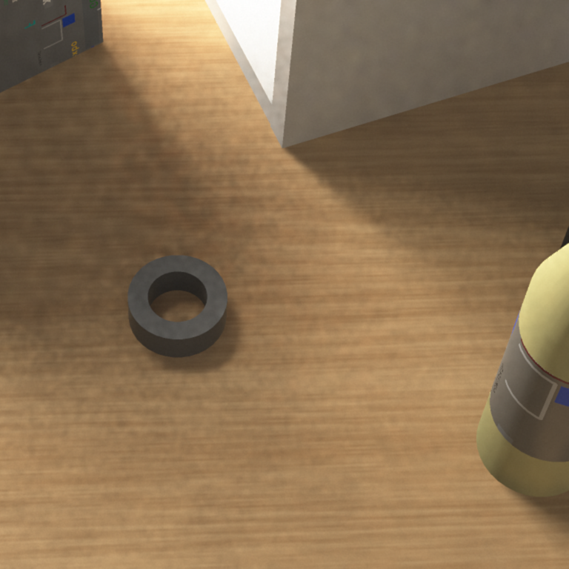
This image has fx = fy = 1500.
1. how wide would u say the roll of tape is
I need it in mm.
about 52 millimetres
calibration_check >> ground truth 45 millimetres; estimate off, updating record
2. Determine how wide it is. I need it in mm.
45 millimetres
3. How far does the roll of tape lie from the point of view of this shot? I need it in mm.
about 700 millimetres
